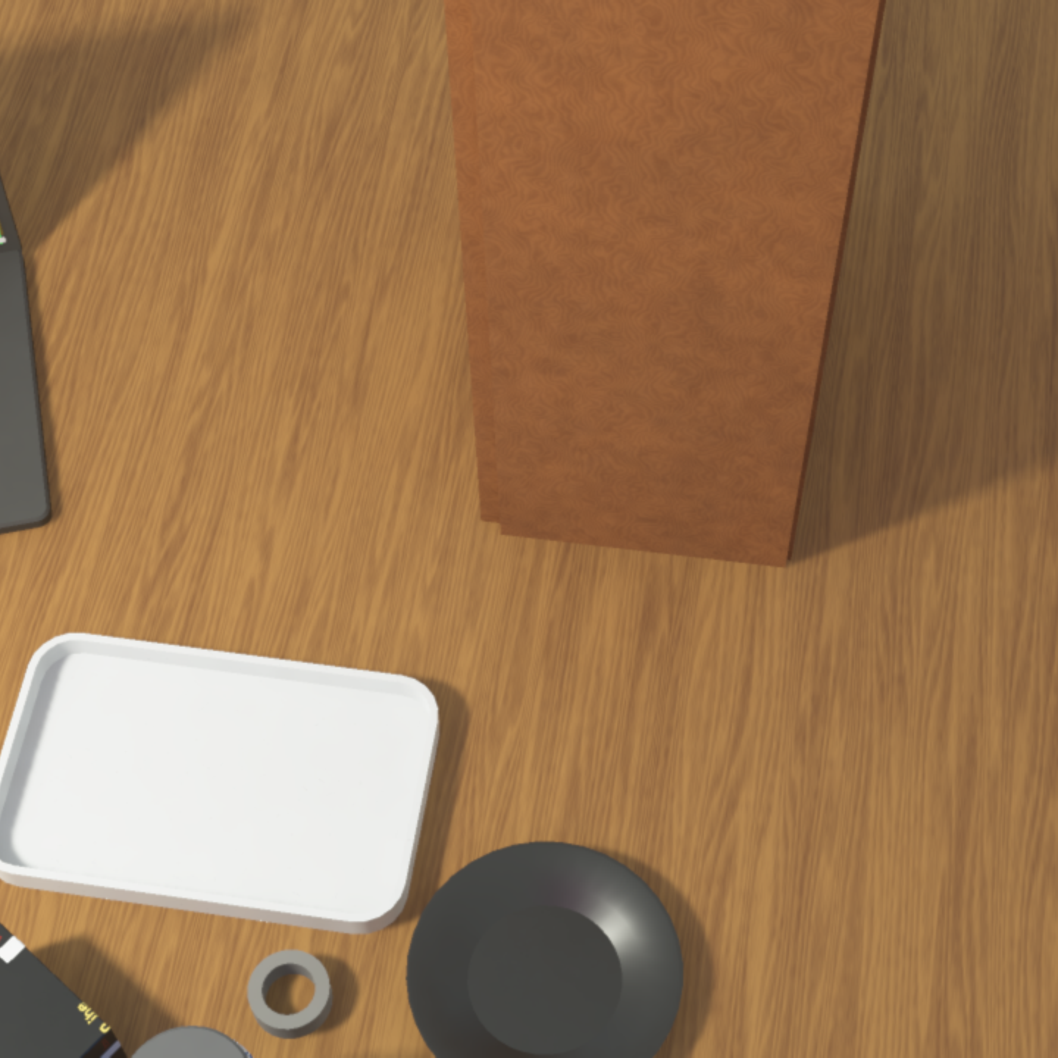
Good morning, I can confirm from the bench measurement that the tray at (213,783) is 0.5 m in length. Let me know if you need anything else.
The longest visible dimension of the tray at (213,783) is 0.5 m.
